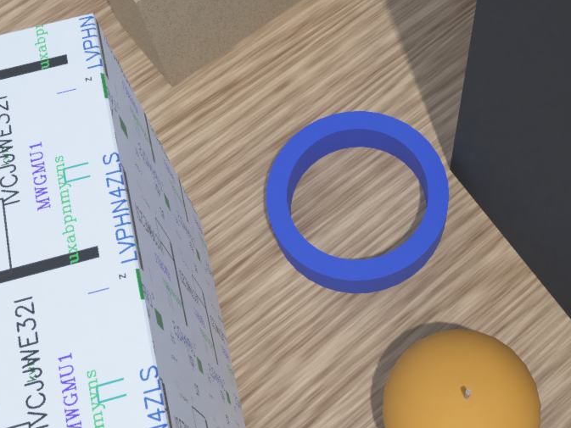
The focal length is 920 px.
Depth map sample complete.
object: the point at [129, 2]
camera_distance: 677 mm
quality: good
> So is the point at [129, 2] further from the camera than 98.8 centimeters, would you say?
no
